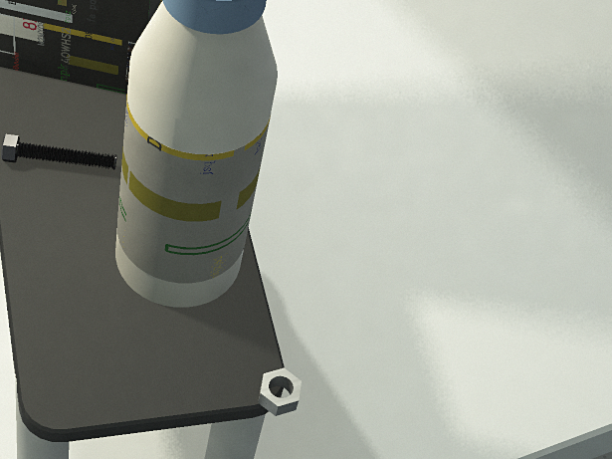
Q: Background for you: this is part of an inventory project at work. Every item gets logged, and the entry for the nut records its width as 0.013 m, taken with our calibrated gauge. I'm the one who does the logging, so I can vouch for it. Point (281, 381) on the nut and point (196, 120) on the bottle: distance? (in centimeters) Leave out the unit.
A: 11.1
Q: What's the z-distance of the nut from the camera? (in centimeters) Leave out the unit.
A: 48.3
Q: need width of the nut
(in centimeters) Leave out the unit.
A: 1.3
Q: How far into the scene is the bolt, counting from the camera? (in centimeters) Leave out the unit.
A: 53.1
